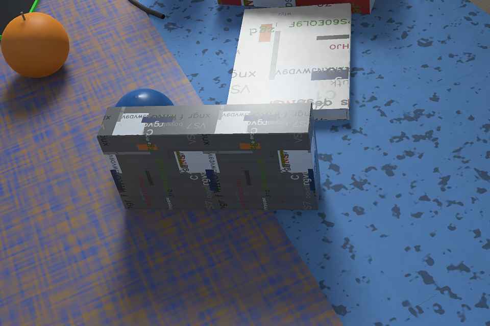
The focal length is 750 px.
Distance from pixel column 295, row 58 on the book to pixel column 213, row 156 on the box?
About 21.7 cm apart.
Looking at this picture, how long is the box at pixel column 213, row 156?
Looks like 18.7 cm.
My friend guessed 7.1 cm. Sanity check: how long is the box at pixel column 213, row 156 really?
18.7 cm or so.
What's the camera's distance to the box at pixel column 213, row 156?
Looks like 64.1 cm.
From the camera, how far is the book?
Roughly 81.1 cm from the viewpoint.
